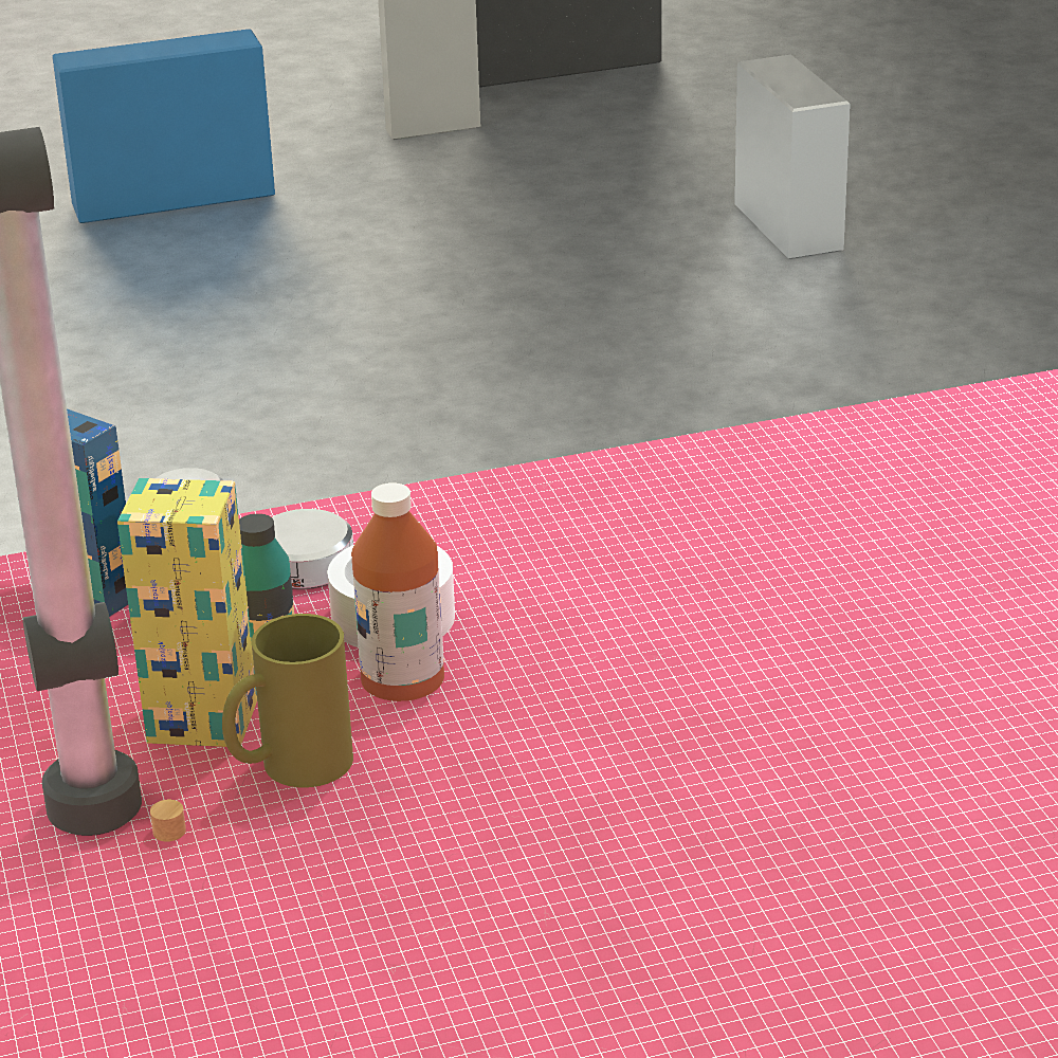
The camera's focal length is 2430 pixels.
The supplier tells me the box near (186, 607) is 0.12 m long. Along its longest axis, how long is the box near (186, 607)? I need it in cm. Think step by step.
Actual size = 12.0 cm, as given
Answer: 12.0 cm
